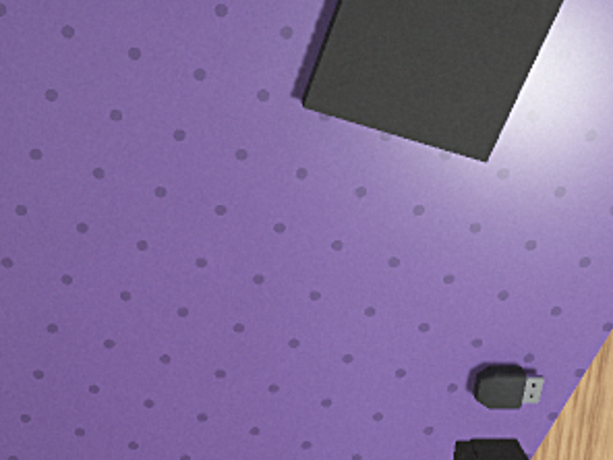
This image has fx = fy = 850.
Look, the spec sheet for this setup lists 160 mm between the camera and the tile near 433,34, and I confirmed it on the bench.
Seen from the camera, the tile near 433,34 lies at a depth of 160 mm.
